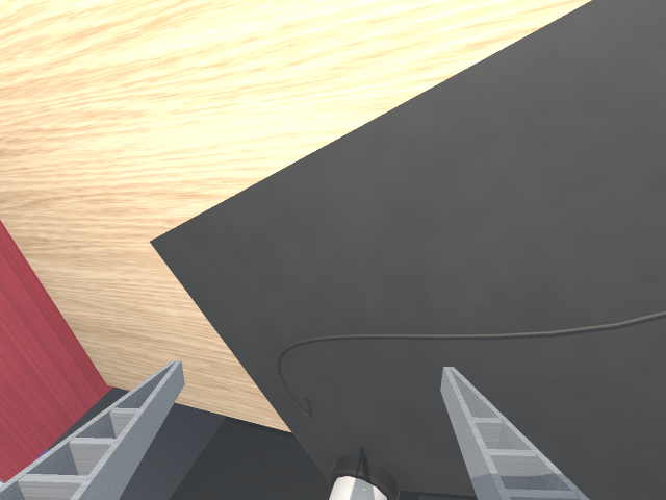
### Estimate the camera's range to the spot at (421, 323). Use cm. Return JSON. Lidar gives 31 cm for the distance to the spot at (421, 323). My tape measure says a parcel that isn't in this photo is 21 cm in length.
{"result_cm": 31}

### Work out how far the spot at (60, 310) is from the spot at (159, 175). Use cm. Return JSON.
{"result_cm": 36.5}

